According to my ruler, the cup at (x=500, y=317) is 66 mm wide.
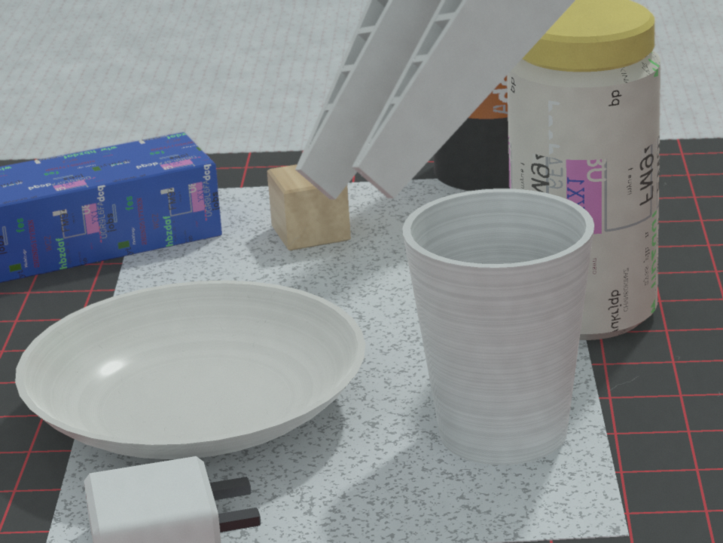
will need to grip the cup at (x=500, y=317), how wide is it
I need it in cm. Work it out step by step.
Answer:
True size: about 6.6 cm (from the question)
There's nothing to calculate: the width is 6.6 cm.
